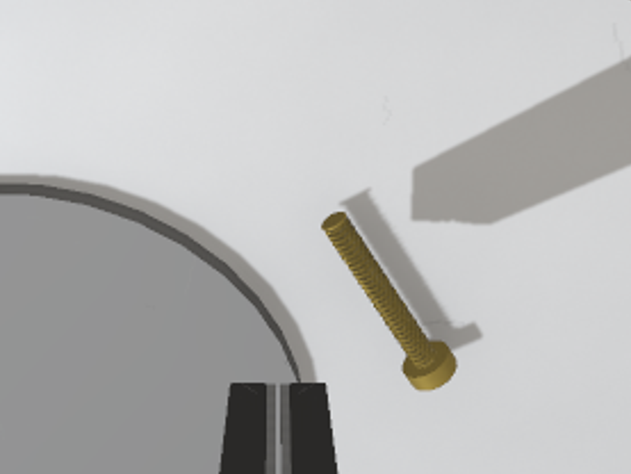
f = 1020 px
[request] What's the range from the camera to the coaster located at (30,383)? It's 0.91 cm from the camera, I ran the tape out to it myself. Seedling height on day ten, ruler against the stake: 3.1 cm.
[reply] About 19.5 cm, going by the photo. Is 0.91 cm a typo?
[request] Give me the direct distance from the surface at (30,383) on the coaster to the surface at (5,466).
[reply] They're about 2.4 cm apart.
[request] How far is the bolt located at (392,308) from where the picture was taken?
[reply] Approximately 18 cm.
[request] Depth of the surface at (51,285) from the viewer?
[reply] Estimated at 18.3 cm.
